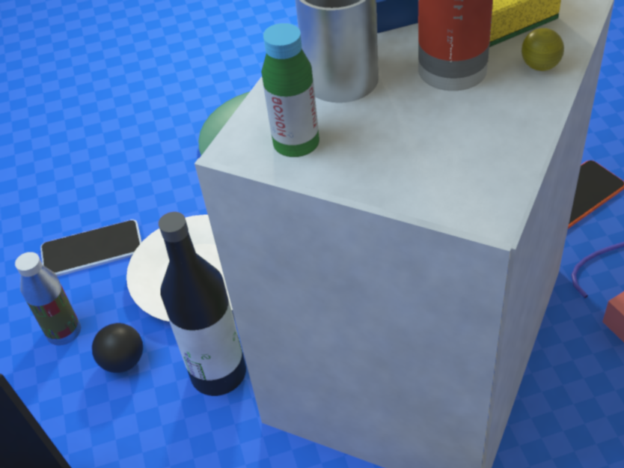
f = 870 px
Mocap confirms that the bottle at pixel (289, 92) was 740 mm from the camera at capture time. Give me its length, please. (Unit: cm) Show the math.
Depth: about 74.0 cm (your figure)
Endpoints: (280, 23), (297, 157)
Size in pixels = sqrt((297 - 280)^2 + (157 - 23)^2) = 135 px
Real size = depth * size in pixels / focal length = 74.0 * 135 / 870 = 11.5 cm
